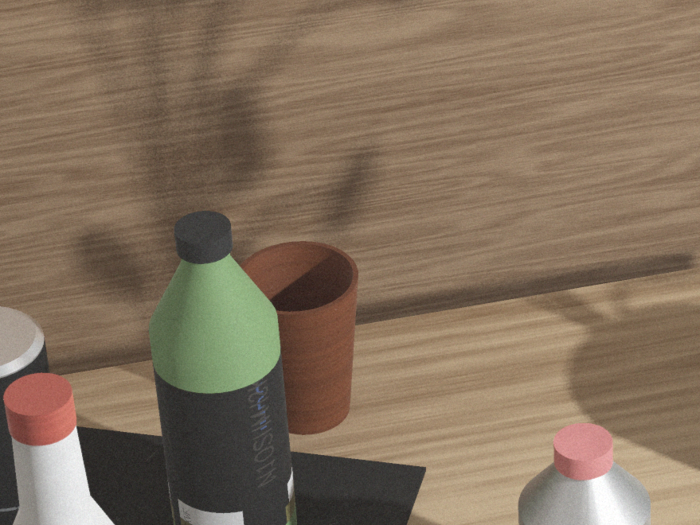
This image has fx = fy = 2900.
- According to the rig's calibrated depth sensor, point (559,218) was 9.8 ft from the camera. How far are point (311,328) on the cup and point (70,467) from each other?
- 1.7 ft
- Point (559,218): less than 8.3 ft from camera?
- No
